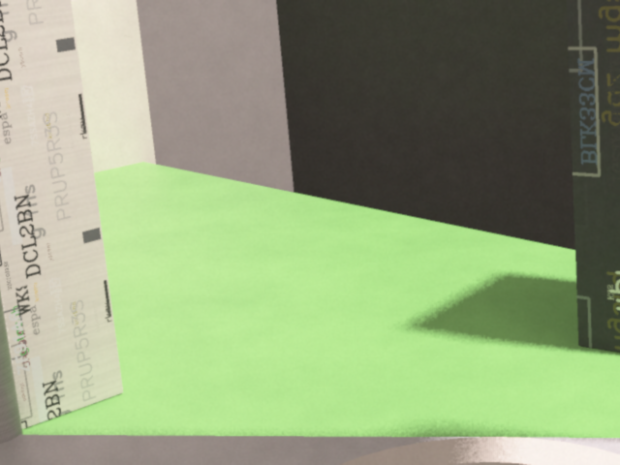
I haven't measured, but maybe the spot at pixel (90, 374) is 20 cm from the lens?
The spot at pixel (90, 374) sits 54.4 cm from the camera.
